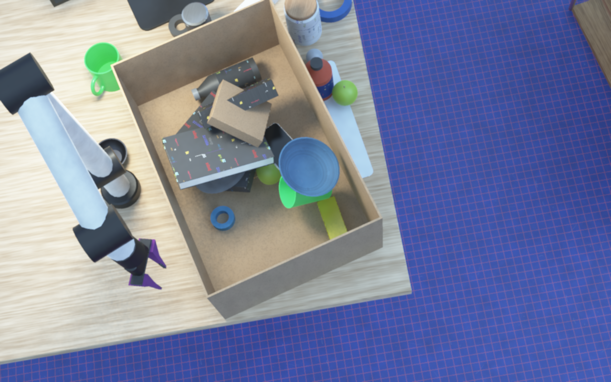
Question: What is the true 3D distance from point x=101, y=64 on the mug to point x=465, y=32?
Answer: about 142 cm

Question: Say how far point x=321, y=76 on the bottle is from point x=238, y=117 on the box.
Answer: about 23 cm

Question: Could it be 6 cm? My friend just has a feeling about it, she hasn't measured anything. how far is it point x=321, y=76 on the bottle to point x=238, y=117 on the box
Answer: about 23 cm

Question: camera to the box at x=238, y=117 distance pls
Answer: about 200 cm

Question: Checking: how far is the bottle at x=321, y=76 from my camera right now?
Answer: about 209 cm

